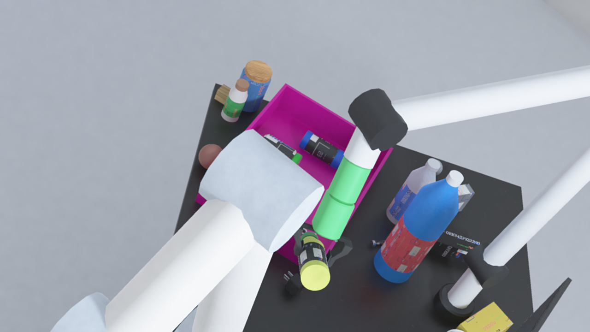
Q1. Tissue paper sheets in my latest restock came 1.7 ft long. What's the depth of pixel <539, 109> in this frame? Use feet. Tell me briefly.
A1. Maybe 13.2 ft.

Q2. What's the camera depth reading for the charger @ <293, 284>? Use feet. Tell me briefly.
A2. Roughly 5.9 ft.

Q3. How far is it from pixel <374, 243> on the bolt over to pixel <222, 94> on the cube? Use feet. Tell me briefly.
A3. approx 1.7 ft

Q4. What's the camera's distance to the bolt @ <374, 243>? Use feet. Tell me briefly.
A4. I'd estimate 6.4 ft.

